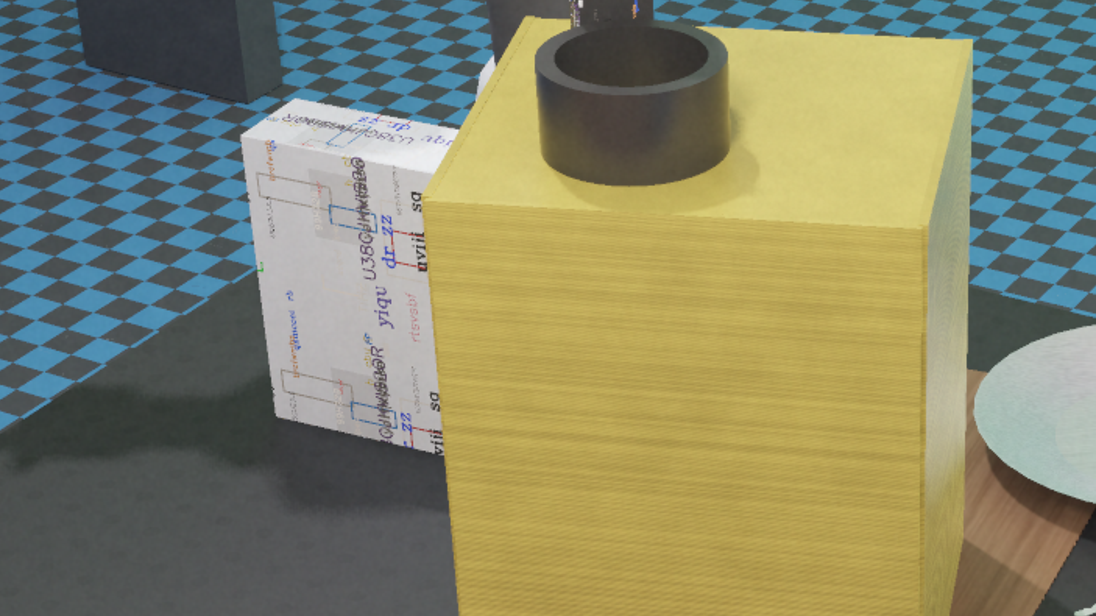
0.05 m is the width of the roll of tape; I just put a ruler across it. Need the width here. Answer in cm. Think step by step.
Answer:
Real span = 5.0 cm (your figure)
No estimate is needed, so the answer is 5.0 cm.
